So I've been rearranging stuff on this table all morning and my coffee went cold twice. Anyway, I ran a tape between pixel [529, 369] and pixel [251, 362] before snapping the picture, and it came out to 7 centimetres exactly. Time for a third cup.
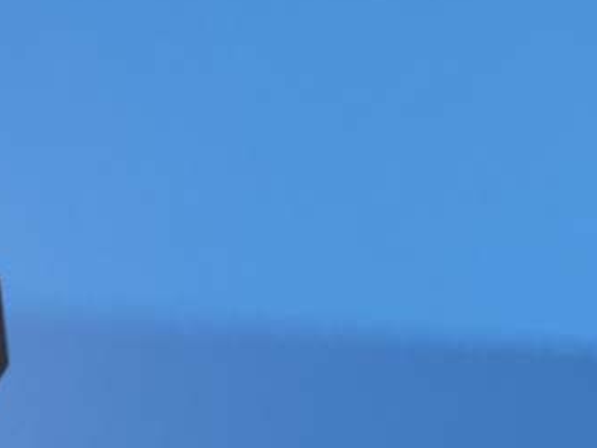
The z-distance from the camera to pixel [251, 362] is 29 centimetres.
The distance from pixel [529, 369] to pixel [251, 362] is 7 centimetres.
